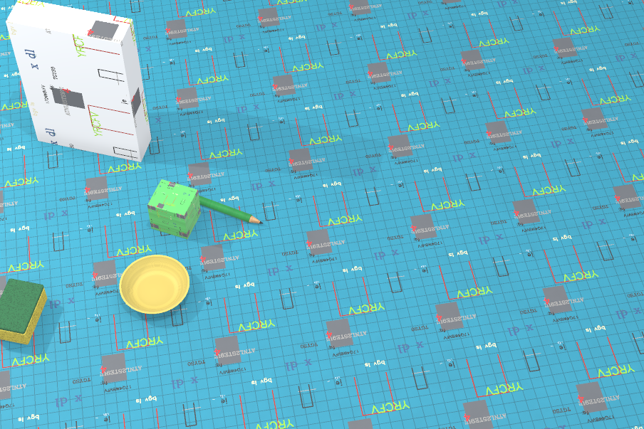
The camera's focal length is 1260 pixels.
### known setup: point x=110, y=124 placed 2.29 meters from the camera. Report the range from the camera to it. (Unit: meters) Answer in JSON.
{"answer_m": 2.29}

